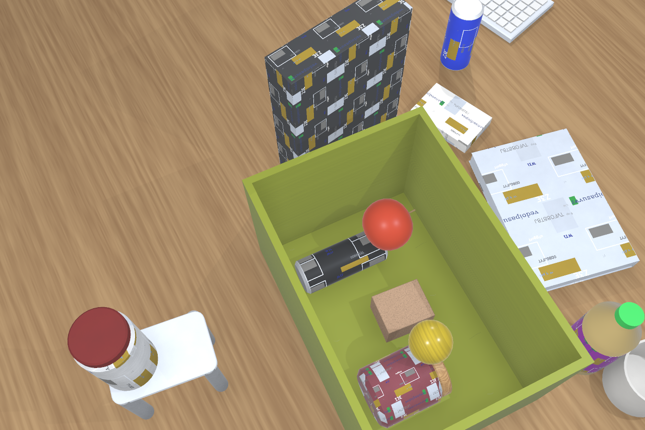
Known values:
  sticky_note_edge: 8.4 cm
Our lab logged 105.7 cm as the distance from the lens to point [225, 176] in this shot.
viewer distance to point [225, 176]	105.7 cm
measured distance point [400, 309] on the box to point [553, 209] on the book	30.3 cm
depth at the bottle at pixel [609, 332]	78.2 cm
